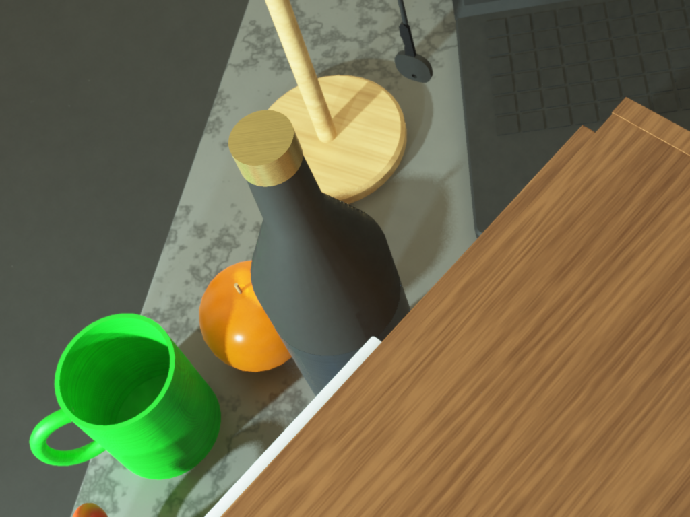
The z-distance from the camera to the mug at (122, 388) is 763 millimeters.
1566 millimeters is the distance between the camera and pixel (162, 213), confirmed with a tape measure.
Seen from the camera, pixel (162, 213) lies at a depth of 1566 millimeters.
